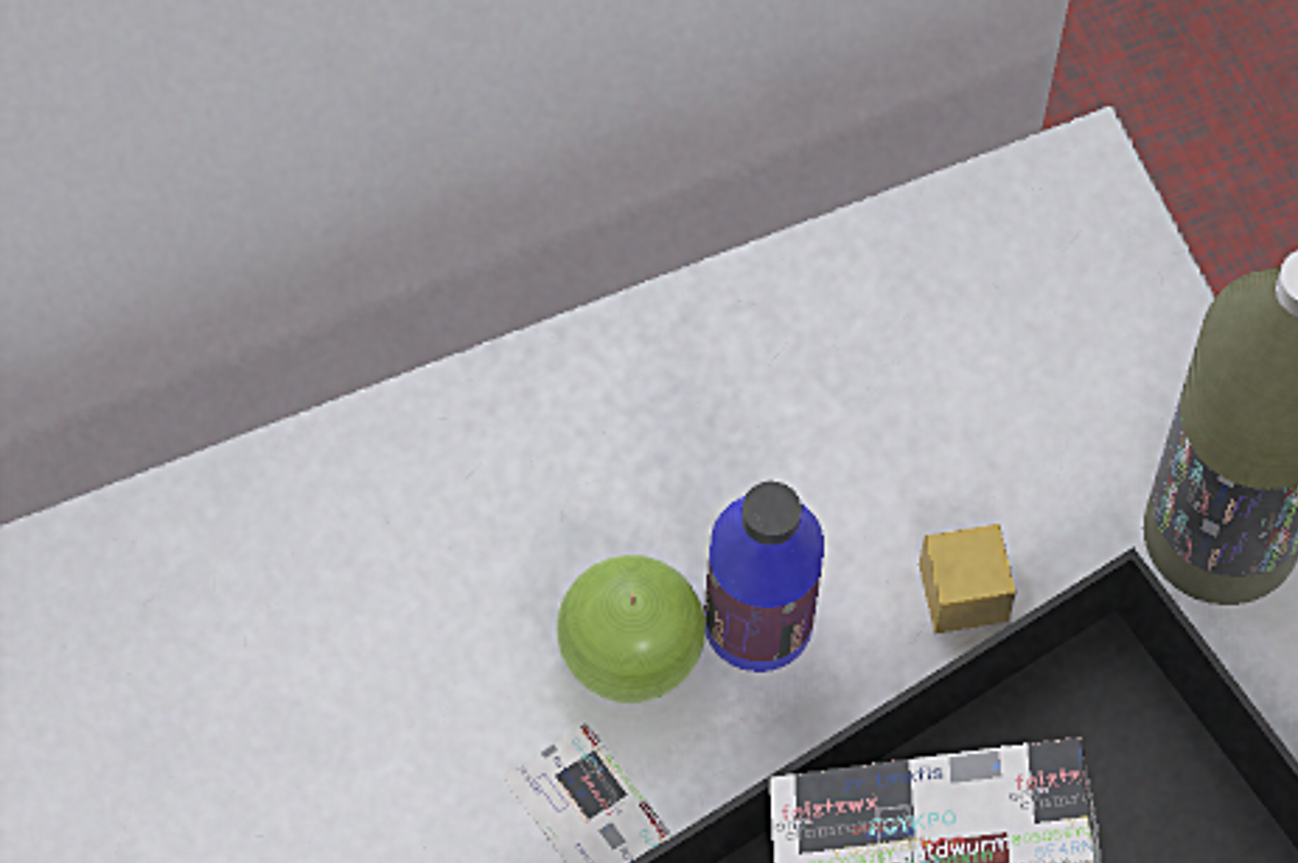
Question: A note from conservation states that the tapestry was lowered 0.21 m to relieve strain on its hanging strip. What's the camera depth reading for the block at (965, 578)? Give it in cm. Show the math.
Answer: True size ~ 4.8 cm
Opposite edges: (923, 586), (1011, 570)
Size in the image = sqrt((1011 - 923)**2 + (586 - 570)**2) = 89 px
Focal length ~ 4600 px
Distance = focal length * true size / size in the image = 4600 * 4.8 / 89 = 248.1 cm
